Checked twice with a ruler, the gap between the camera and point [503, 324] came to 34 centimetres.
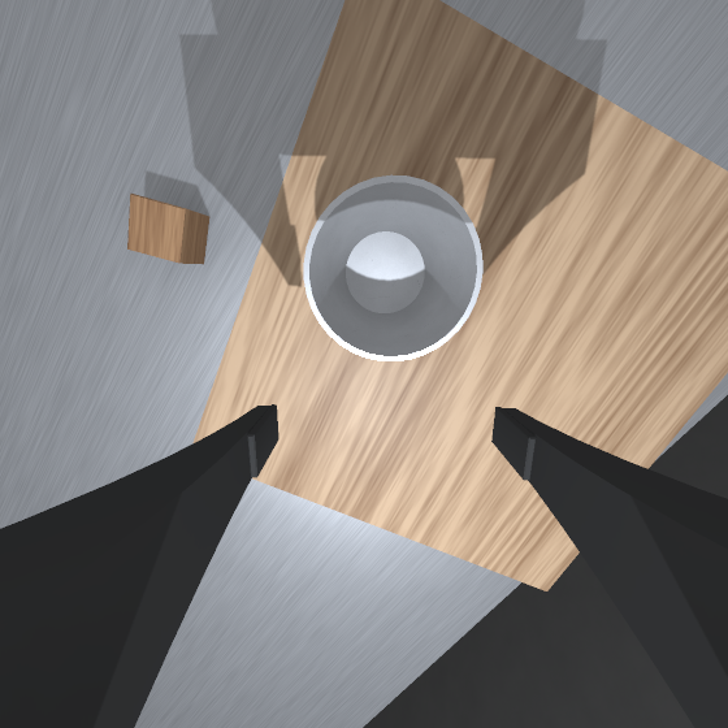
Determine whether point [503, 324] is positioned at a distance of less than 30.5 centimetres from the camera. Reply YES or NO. NO
